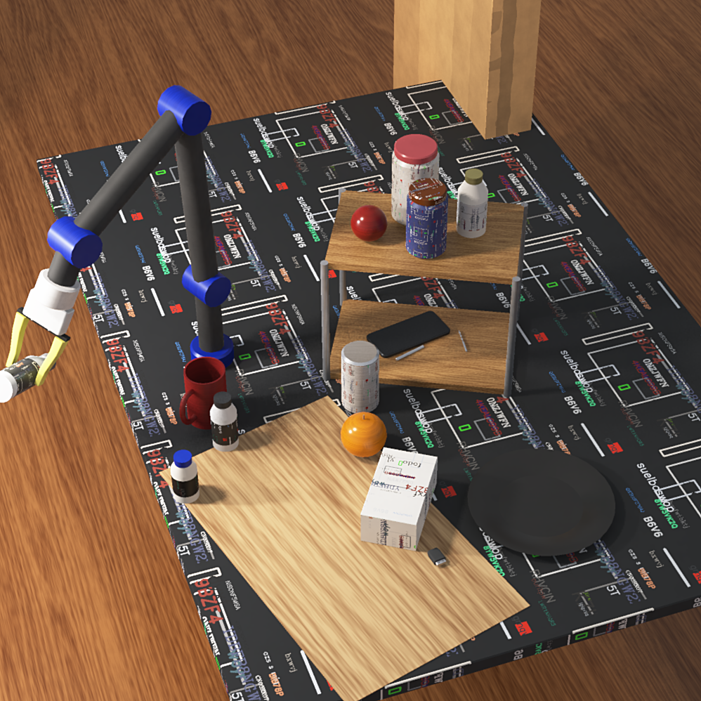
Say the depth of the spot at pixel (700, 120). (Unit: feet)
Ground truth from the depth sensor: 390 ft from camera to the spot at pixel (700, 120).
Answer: That 390 ft doesn't fit this picture. I'd estimate 15.7 ft.
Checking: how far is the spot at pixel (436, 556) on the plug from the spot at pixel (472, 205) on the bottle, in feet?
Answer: 2 ft
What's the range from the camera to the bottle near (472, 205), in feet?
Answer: 9.2 ft
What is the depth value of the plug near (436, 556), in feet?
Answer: 8.7 ft
